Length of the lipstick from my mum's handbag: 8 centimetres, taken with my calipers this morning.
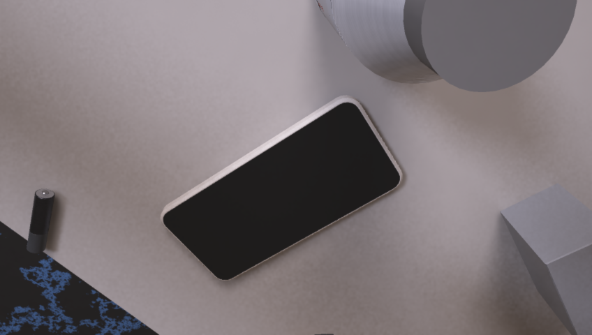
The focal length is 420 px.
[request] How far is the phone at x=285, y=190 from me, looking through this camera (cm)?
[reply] ~25 centimetres
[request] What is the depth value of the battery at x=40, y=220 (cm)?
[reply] ~26 centimetres
